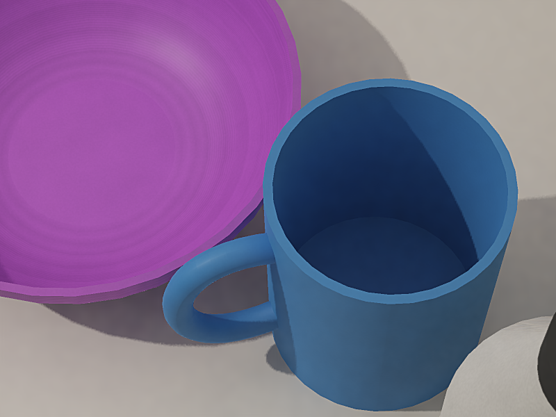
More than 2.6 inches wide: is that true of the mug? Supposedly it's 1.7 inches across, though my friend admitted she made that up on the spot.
Yes.
